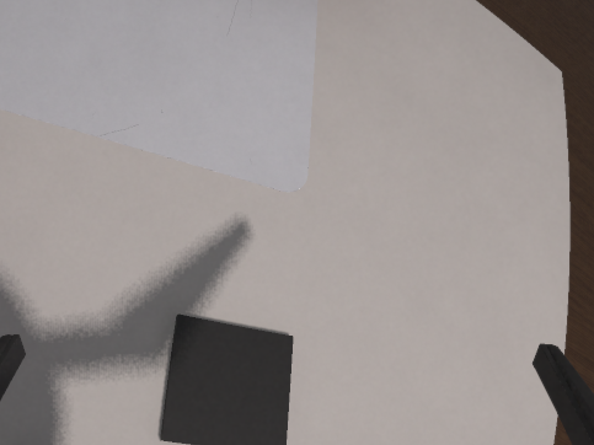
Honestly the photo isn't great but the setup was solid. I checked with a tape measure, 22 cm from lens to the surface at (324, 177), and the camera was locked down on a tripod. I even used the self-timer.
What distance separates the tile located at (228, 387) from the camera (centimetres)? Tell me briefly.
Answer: 16 cm.
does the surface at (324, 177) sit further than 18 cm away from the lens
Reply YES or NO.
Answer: YES
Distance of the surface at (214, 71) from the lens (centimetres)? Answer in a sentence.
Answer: That's 22 cm.
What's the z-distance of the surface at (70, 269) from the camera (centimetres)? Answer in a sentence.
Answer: The depth is 16 cm.
